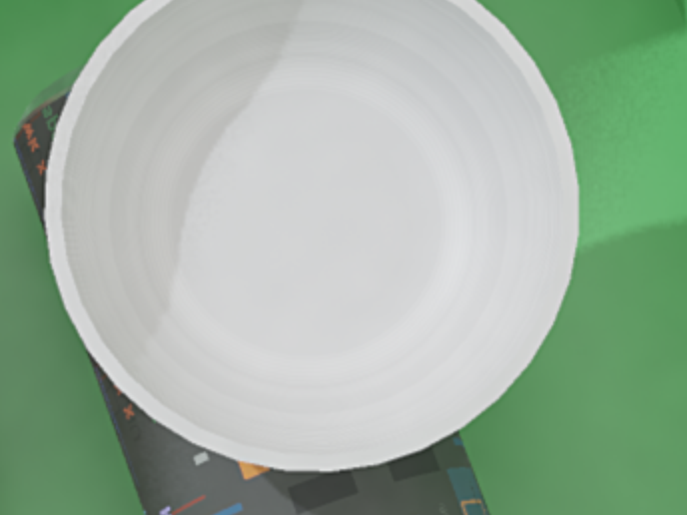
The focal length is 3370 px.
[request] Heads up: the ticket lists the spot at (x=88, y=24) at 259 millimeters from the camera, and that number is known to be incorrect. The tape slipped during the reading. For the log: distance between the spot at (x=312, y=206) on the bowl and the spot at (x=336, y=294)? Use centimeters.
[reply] 1.8 cm.
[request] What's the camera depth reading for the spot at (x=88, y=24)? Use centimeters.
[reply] 74.3 cm.
